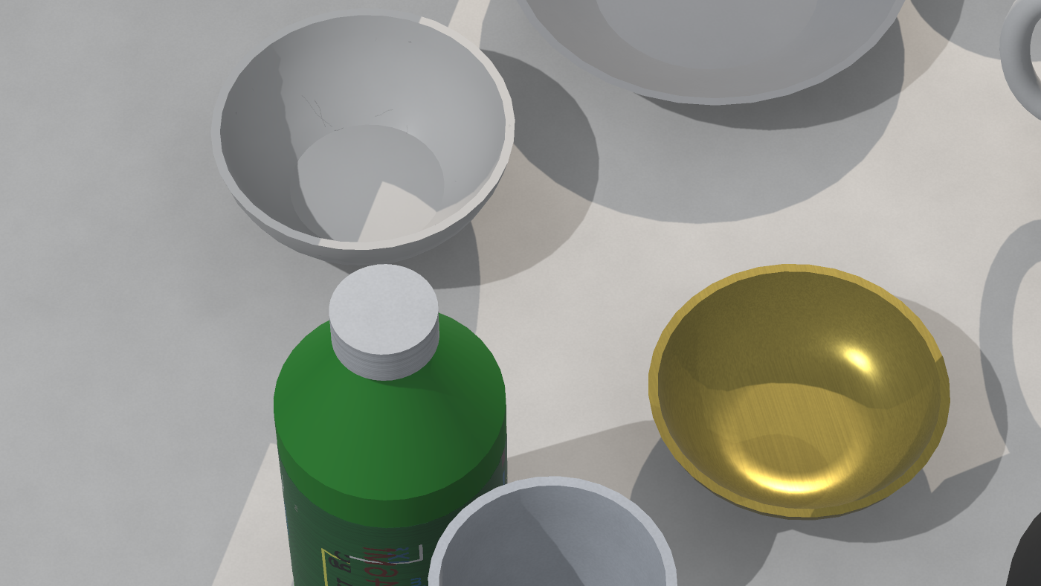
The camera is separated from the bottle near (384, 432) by 0.927 metres.
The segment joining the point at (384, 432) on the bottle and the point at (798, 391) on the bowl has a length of 0.196 metres.
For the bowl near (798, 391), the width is 0.094 metres.
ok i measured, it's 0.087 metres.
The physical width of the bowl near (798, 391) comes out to 0.087 metres.
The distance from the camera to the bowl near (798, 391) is 0.992 metres.
